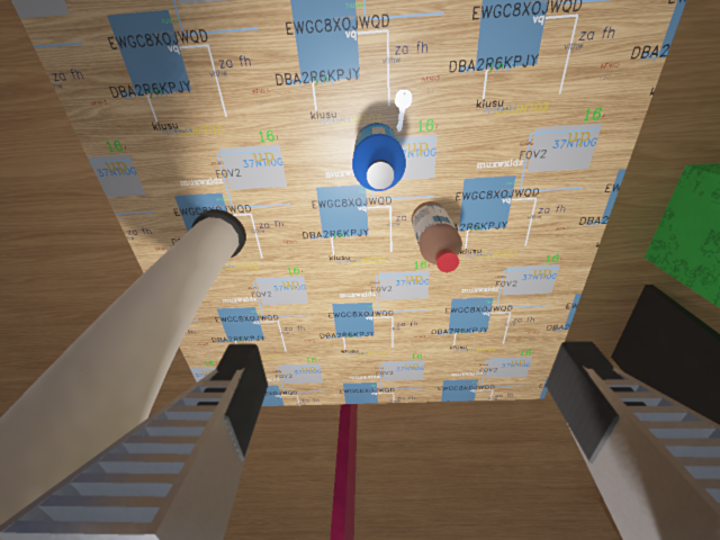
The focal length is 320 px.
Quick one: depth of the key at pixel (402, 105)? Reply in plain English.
Its depth is about 46.9 cm.
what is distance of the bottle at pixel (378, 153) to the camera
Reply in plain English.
The depth is 37.2 cm.
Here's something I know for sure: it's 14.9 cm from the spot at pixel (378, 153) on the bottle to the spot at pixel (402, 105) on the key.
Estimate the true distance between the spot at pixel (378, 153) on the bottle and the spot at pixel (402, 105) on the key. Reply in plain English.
I'll go with the given 14.9 cm.
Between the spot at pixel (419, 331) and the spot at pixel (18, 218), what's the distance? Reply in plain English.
It comes to 169.5 cm.
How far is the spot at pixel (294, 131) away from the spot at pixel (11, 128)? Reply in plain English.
I get 134.6 cm.
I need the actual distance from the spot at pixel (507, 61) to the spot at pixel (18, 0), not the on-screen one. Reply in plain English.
64.9 cm
